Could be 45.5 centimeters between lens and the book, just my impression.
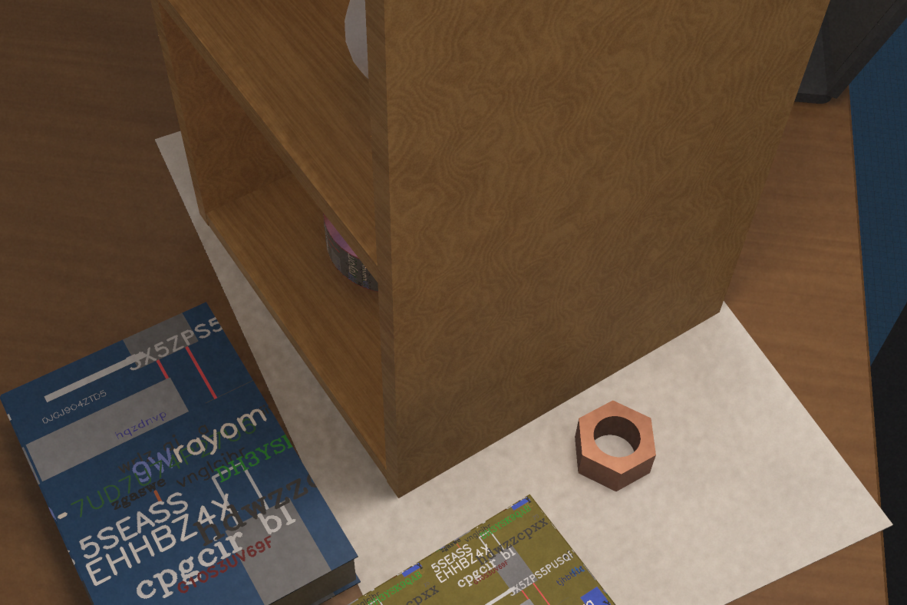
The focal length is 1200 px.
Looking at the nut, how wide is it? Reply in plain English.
The width of the nut is 4.3 centimeters.
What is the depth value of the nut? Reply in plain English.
The depth at the nut is 64.7 centimeters.
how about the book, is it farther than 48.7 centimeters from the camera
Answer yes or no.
Yes.
